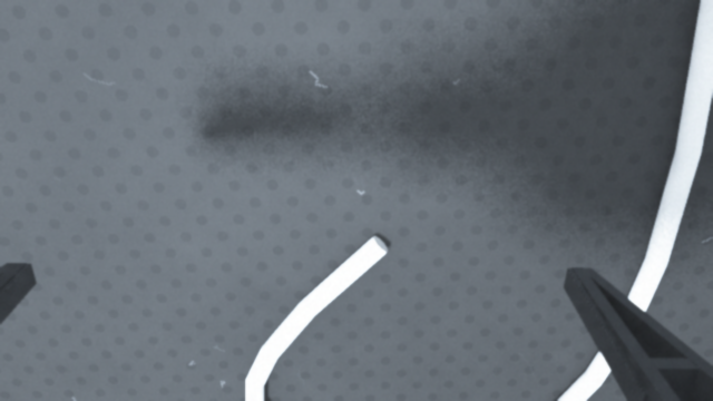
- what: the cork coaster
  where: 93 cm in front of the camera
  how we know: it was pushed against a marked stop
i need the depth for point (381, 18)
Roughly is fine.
around 16 cm
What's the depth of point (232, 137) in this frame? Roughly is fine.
around 18 cm
